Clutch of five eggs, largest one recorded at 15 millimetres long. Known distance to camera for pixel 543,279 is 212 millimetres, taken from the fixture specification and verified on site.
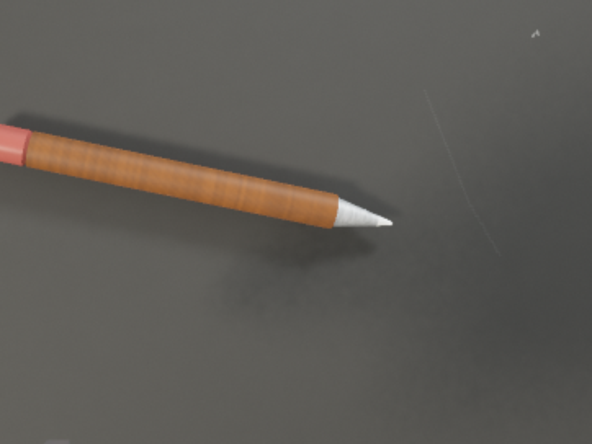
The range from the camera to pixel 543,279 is 212 millimetres.
